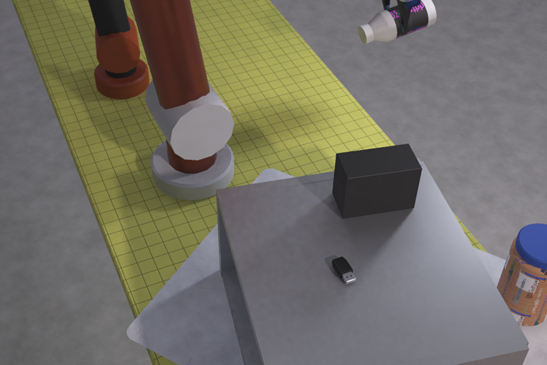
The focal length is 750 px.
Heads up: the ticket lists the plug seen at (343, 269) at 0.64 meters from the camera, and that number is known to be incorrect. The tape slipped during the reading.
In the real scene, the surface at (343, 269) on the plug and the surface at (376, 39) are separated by 0.493 meters, point to point.
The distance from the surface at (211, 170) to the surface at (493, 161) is 1.697 meters.
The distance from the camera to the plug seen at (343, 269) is 0.877 meters.
